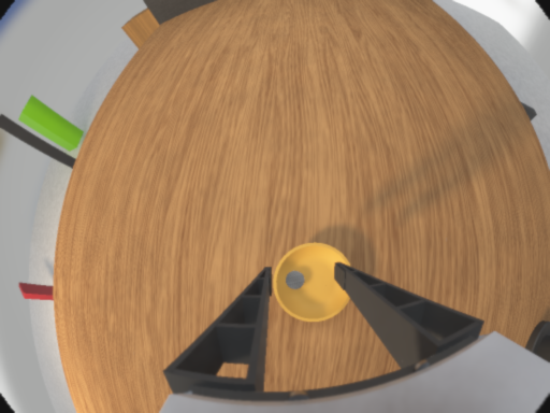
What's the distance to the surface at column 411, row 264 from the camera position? Maybe 18.3 centimeters.
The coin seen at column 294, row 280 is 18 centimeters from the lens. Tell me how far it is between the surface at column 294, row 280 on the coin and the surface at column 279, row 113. 19.6 centimeters
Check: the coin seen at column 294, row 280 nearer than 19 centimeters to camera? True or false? True.
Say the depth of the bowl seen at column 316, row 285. That's 17.8 centimeters.
